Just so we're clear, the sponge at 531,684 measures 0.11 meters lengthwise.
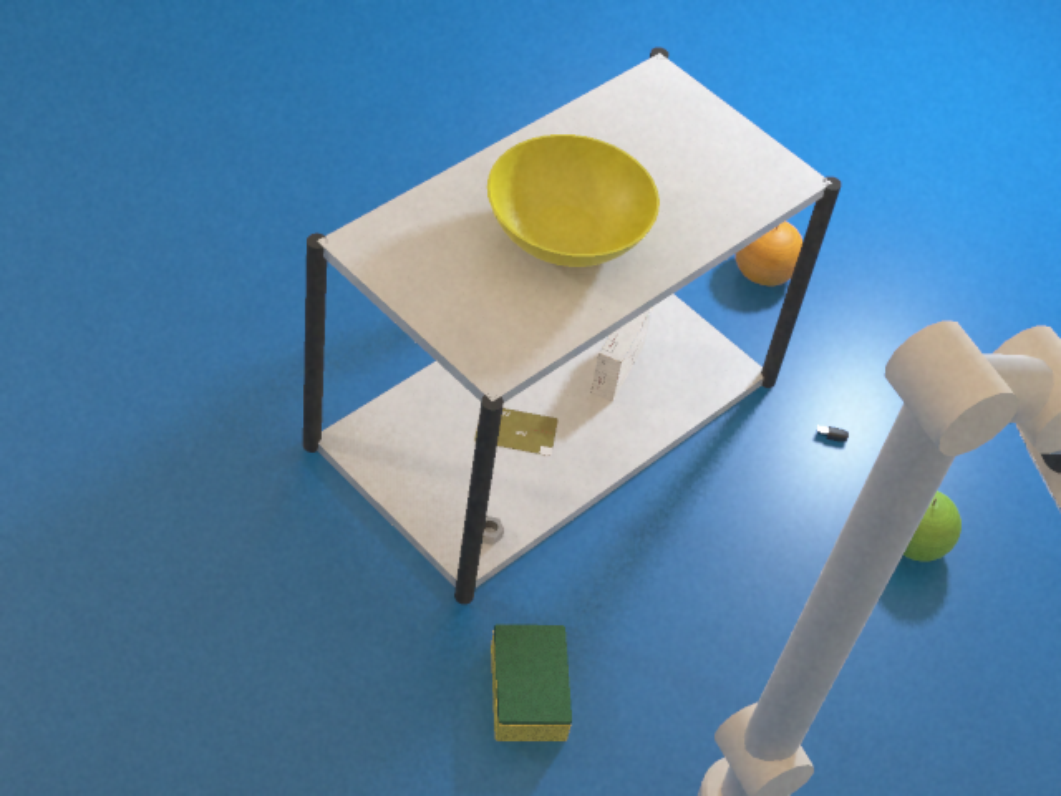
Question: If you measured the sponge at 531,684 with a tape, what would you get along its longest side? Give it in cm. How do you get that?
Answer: True size ≈ 11.0 cm, as given
There's nothing to calculate: the length is 11.0 cm.
